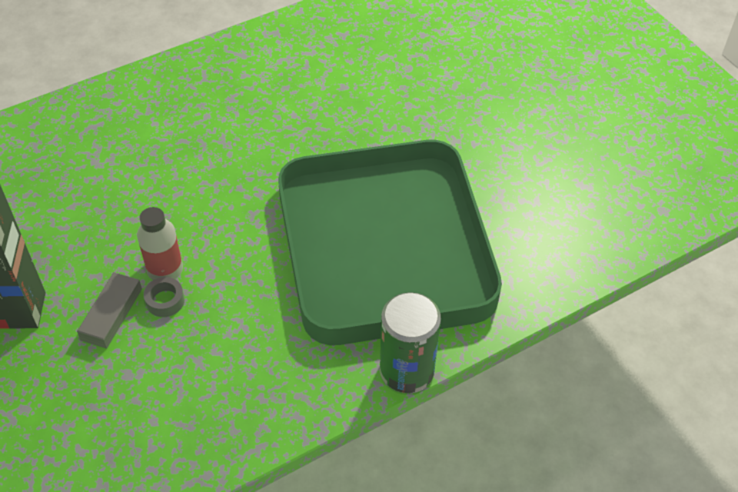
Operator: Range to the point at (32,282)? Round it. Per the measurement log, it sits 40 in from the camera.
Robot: The depth of the point at (32,282) is 40 in.
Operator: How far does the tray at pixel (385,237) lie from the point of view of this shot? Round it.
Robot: The distance between the lens and the tray at pixel (385,237) is 44 in.
